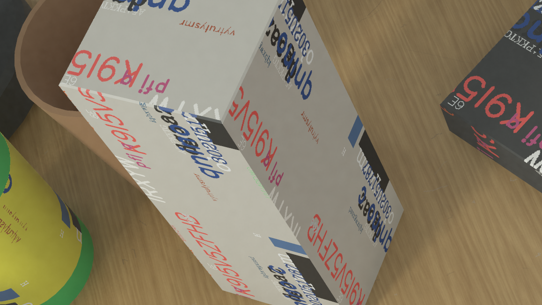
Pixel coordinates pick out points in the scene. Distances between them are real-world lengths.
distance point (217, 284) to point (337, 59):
13.7 cm
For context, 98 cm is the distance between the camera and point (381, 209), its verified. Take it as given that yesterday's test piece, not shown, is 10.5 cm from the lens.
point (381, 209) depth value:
98 cm
